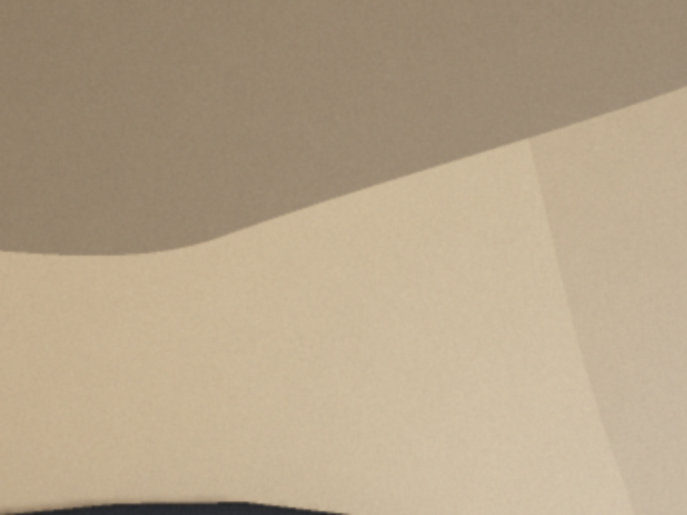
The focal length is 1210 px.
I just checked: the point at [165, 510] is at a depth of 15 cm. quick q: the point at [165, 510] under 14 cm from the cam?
no

